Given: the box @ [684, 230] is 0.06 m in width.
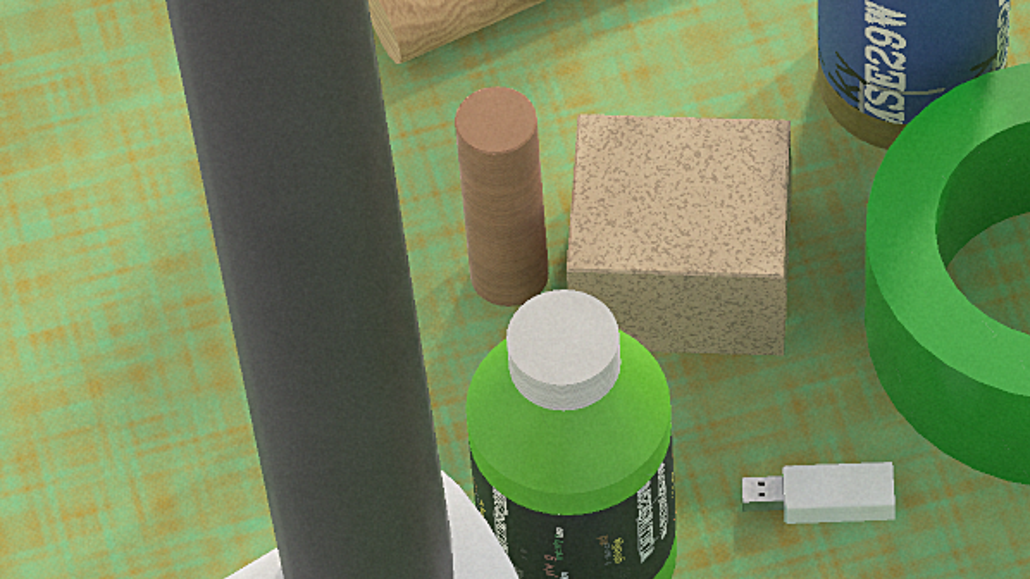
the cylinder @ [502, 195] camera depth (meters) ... 1.54
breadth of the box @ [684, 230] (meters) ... 0.06
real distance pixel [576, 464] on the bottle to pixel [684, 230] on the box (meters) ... 0.11
